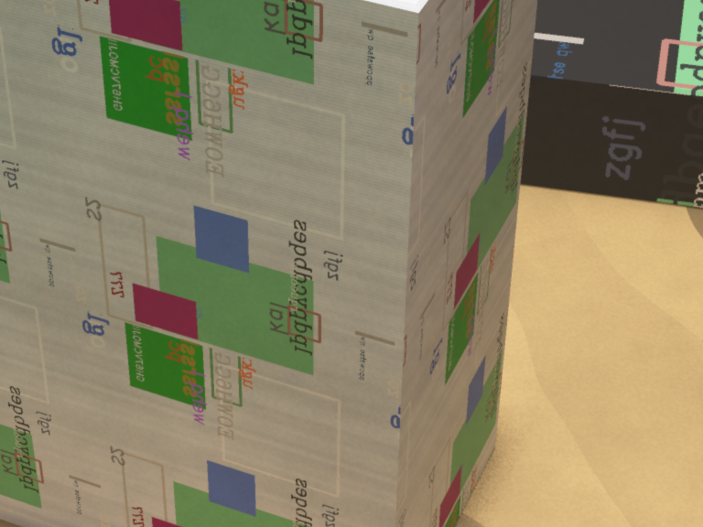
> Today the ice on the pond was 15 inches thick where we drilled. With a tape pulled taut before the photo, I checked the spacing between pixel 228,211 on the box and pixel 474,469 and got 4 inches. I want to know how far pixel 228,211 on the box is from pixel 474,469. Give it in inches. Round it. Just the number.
4
